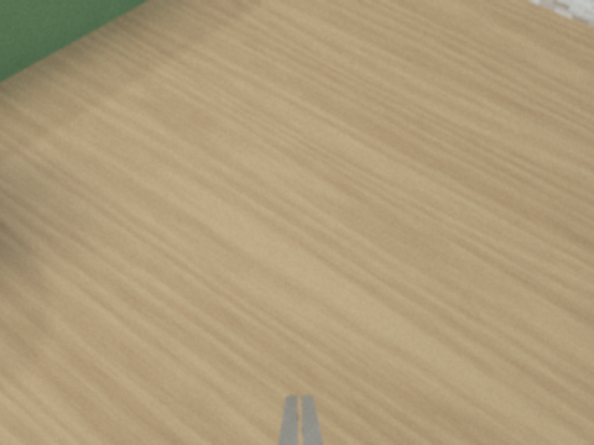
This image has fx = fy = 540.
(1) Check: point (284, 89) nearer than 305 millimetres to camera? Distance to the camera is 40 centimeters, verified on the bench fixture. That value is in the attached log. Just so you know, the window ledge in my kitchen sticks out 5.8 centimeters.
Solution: nope
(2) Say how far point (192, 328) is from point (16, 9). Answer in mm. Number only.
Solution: 259
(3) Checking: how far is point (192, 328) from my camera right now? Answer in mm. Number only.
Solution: 308
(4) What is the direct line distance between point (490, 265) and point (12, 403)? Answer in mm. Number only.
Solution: 282
